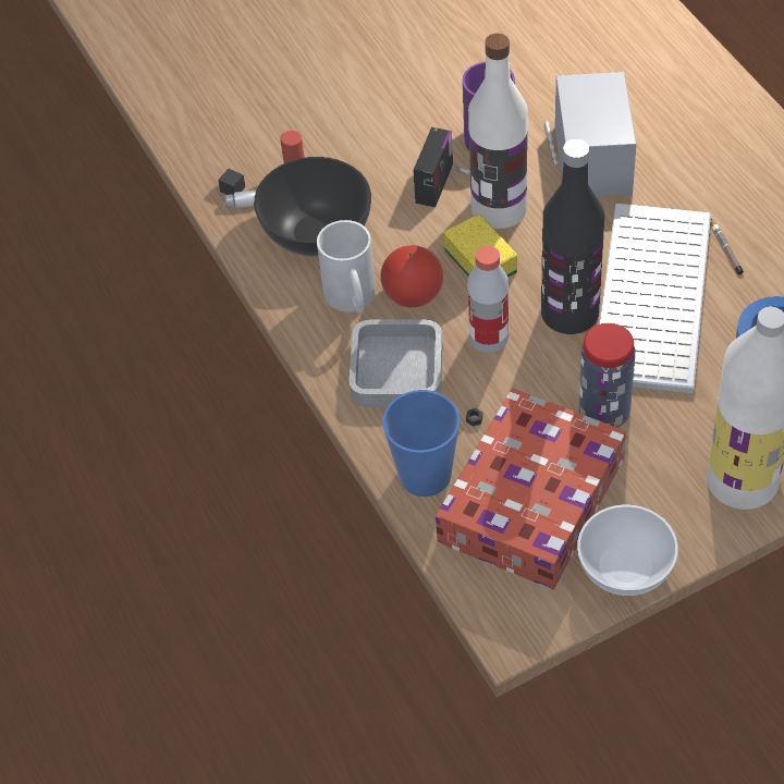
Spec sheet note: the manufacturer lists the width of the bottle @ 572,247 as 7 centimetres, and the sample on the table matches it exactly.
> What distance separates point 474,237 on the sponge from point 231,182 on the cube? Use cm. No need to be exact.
The 3D distance between point 474,237 on the sponge and point 231,182 on the cube comes to 34 centimetres.
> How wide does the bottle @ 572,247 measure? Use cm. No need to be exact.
The span of the bottle @ 572,247 from edge to edge is 7 centimetres.
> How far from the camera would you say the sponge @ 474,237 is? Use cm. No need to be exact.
The sponge @ 474,237 has a depth from the camera of 227 centimetres.
